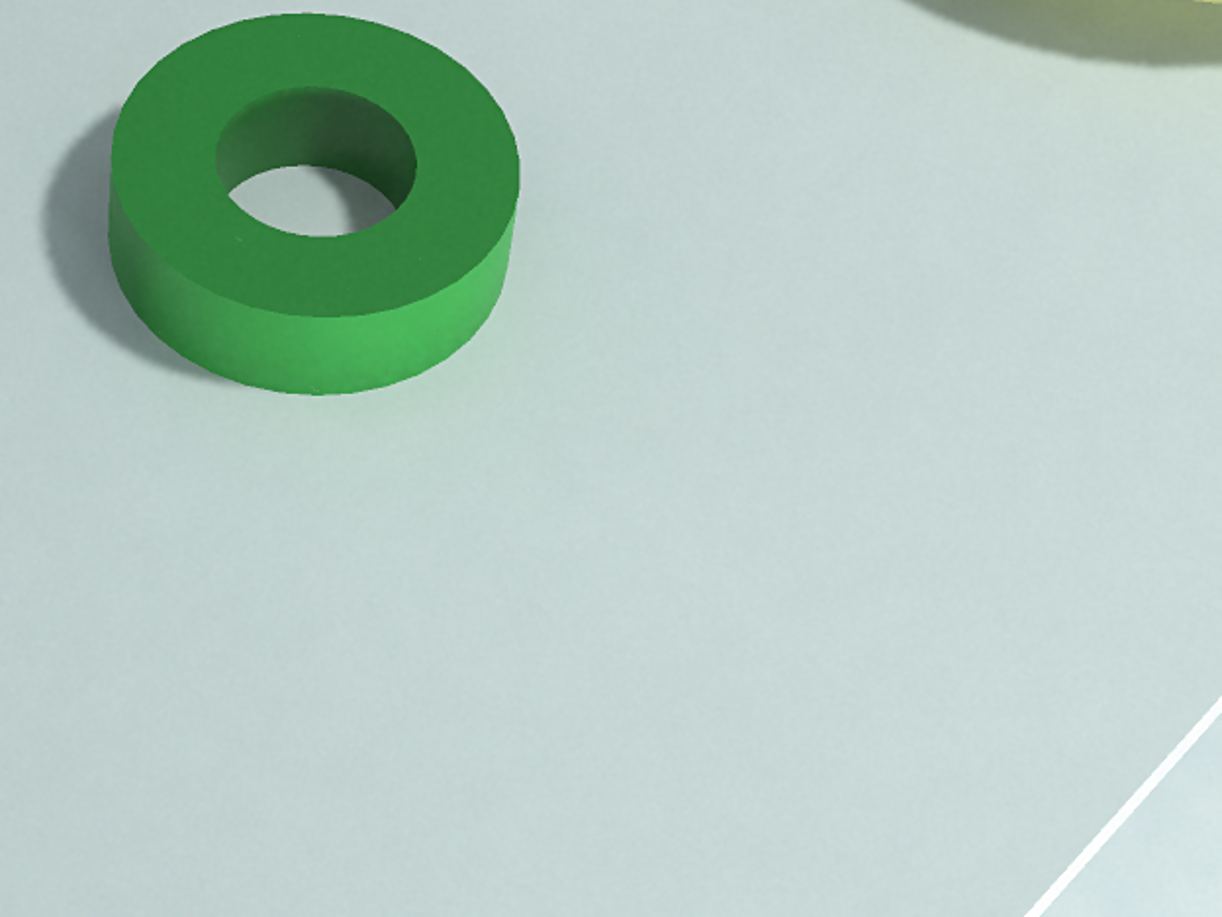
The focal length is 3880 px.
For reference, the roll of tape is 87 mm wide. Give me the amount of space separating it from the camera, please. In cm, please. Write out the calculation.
Real span ≈ 8.7 cm (your figure)
Endpoints: (110, 188), (514, 219)
Apparent span = √((514 − 110)² + (219 − 188)²) = 405 px
Depth = focal length × real span ÷ apparent span = 3880 × 8.7 ÷ 405 = 83.3 cm
